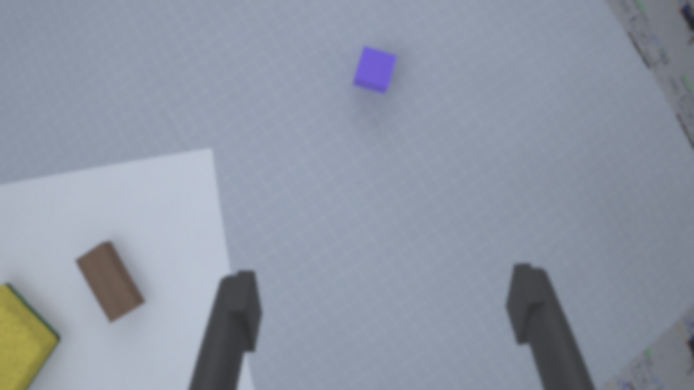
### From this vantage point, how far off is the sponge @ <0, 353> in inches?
About 12.7 inches

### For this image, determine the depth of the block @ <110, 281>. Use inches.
About 13.4 inches

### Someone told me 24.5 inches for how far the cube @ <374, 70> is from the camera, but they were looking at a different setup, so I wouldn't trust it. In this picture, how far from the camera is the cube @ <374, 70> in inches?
About 13.4 inches

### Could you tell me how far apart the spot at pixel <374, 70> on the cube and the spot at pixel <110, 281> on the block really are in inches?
About 9.2 inches

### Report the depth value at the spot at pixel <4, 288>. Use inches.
About 13.4 inches

